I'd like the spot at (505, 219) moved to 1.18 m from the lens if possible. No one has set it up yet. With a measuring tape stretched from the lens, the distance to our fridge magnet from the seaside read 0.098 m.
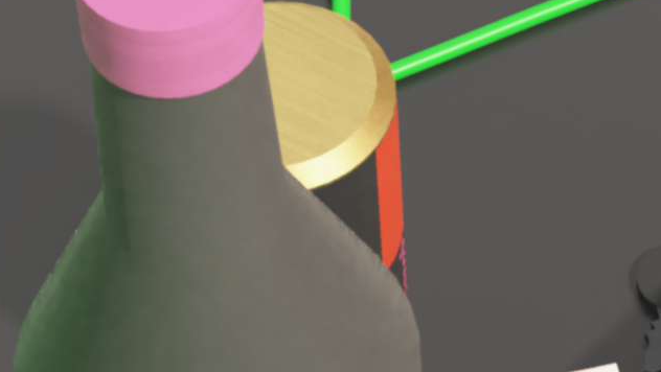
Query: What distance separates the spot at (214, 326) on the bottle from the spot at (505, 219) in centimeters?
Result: About 29.9 cm
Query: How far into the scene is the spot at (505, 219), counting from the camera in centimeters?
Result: About 90.5 cm
